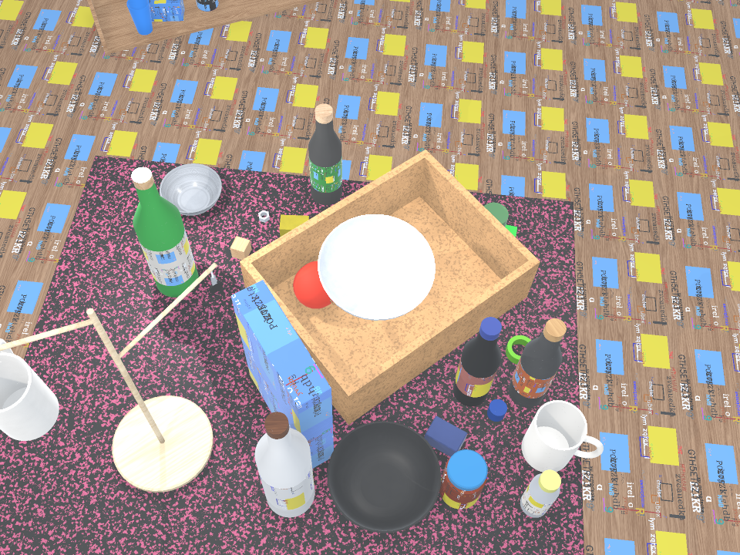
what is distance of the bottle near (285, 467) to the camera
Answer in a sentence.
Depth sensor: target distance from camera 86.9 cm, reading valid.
The depth is 86.9 cm.
